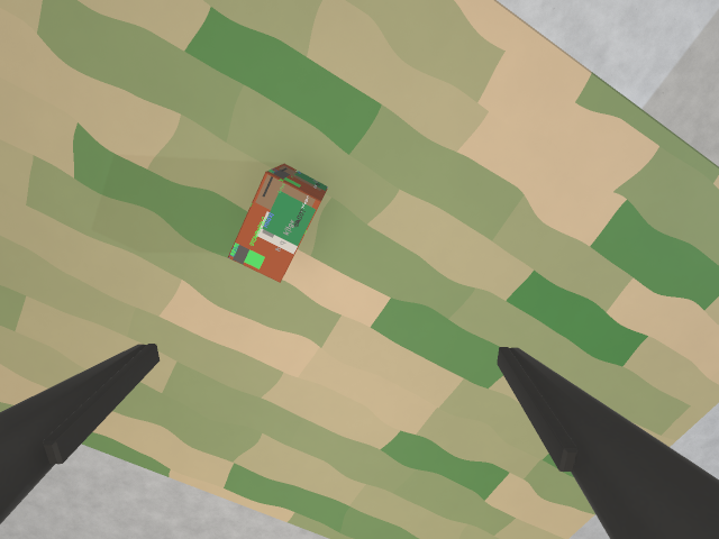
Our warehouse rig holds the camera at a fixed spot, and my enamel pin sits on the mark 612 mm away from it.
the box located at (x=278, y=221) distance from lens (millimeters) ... 272
